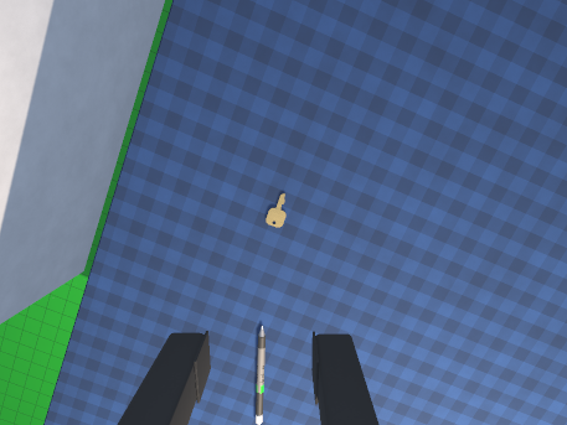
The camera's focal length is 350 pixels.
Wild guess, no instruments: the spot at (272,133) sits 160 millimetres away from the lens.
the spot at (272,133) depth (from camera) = 386 millimetres
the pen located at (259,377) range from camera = 435 millimetres
